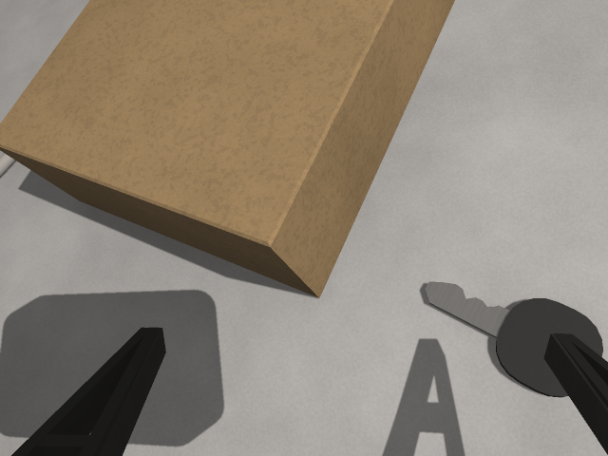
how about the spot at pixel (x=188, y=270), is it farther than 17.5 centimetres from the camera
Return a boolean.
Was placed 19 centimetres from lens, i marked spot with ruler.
True
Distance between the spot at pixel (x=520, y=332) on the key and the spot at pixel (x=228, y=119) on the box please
11 centimetres
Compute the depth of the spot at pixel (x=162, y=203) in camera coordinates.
14.1 centimetres
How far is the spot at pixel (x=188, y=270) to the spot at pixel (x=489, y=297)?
11.3 centimetres
